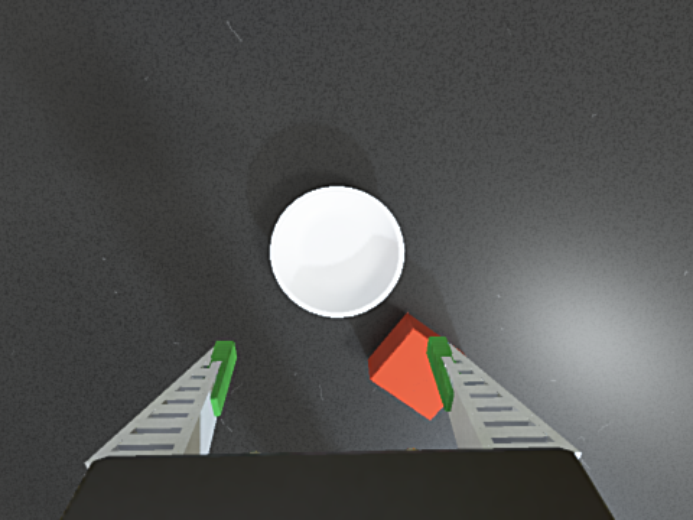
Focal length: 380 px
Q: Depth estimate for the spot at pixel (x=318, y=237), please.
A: around 258 mm
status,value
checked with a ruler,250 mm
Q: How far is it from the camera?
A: 250 mm
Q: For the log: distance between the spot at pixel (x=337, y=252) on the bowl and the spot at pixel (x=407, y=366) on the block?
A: around 87 mm
